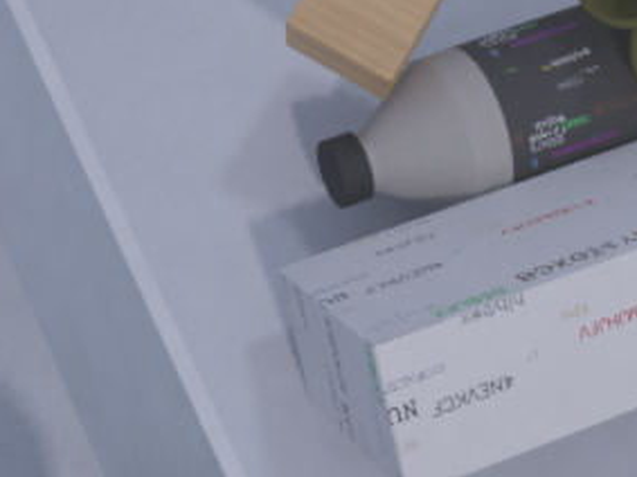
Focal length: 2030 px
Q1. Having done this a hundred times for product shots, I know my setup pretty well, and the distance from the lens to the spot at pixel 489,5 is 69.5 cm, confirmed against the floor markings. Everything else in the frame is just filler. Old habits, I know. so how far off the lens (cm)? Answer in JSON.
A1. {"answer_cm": 69.5}

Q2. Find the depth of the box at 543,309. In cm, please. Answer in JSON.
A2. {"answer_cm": 55}

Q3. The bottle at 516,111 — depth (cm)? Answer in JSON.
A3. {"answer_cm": 61.6}

